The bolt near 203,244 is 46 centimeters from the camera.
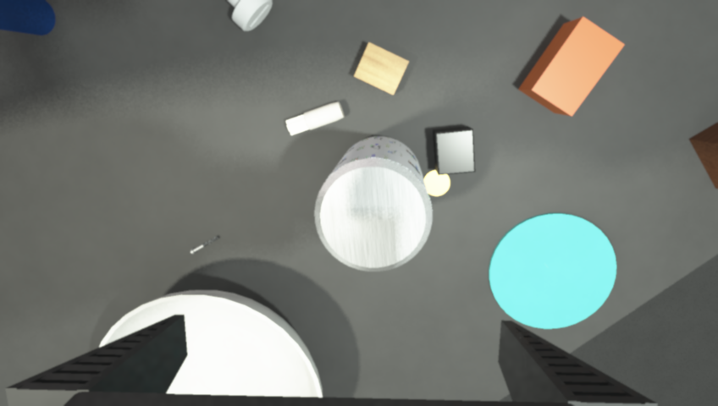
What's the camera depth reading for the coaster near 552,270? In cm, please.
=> 44
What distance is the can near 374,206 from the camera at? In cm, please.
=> 30
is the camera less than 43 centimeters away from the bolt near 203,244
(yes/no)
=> No.
